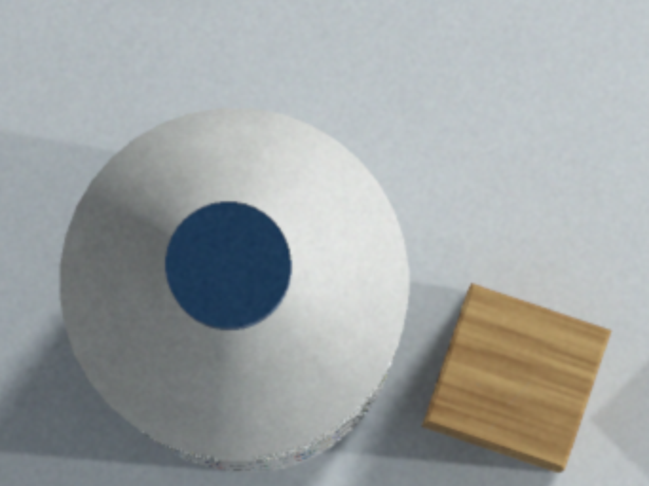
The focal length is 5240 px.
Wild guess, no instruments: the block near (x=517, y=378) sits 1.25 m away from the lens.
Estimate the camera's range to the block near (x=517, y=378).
1.51 m.
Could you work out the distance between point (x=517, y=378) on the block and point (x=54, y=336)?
0.14 m
